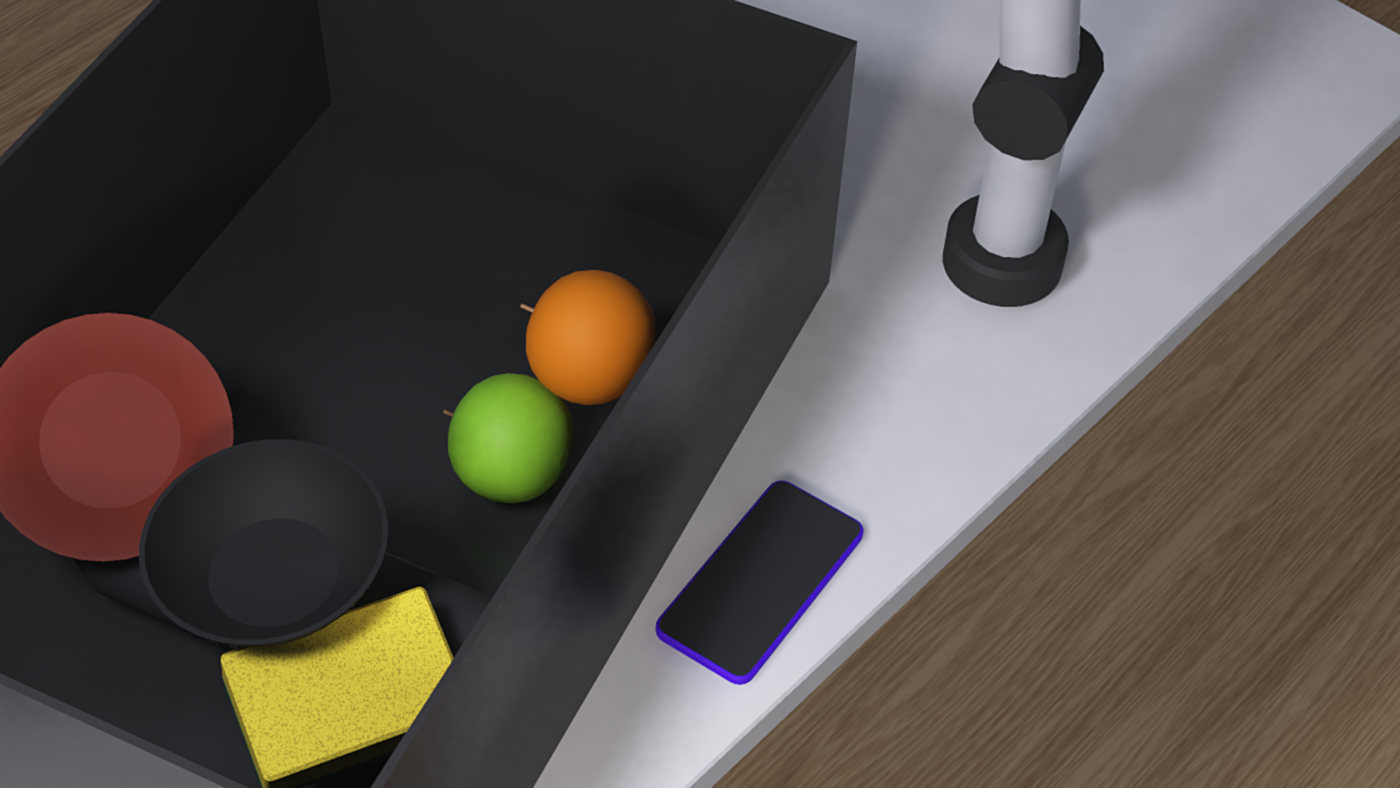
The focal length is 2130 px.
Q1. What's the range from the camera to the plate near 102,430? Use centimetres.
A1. 122.7 cm

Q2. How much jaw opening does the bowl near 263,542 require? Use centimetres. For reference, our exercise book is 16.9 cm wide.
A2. 13.1 cm

